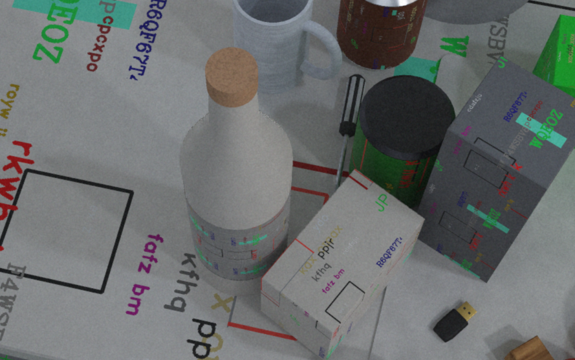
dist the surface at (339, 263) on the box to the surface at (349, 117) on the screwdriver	18 centimeters
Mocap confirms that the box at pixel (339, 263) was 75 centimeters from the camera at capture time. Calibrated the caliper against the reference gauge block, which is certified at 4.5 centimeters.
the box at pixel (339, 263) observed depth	75 centimeters
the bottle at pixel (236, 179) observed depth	64 centimeters
